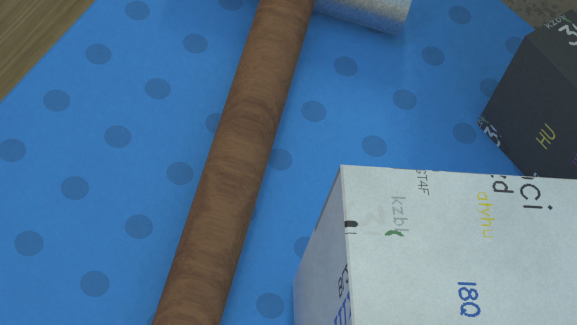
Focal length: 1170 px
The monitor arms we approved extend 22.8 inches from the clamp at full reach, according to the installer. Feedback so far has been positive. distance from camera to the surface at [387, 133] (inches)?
20.9 inches
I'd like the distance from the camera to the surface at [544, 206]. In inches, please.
16.1 inches
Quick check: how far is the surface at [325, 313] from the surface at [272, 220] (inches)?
3.5 inches
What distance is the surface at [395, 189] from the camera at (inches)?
15.8 inches
